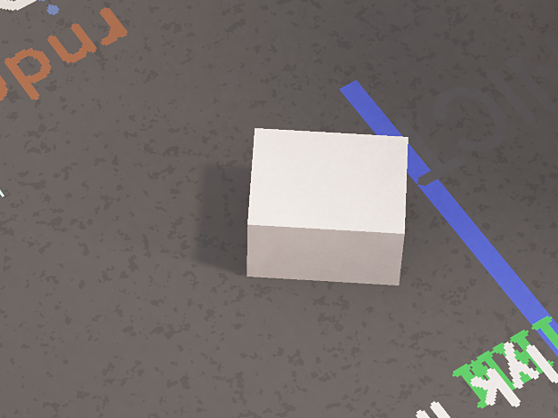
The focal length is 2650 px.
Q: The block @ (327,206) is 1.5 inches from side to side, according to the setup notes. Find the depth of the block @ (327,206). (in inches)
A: 25.7 inches.
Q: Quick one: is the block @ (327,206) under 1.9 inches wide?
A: Yes.
